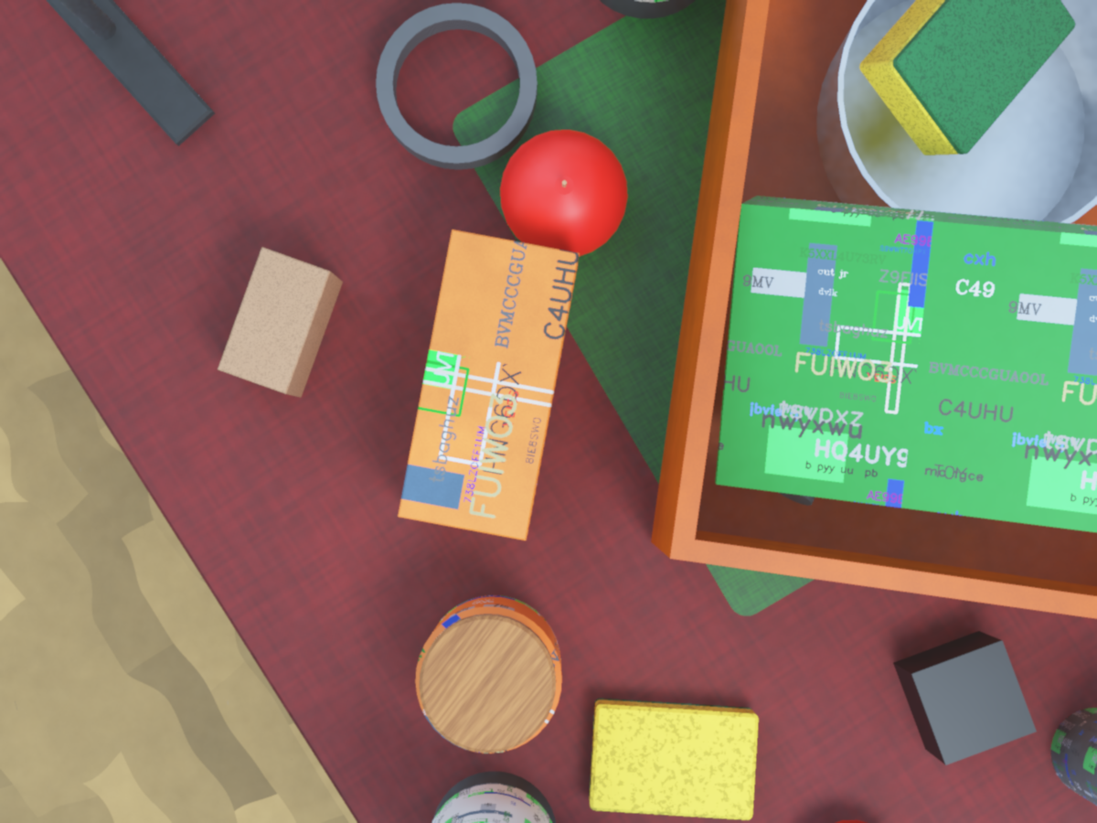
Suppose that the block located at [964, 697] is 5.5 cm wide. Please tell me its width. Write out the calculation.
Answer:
Physical span = 5.5 cm (as stated)
There's nothing to calculate: the width is 5.5 cm.
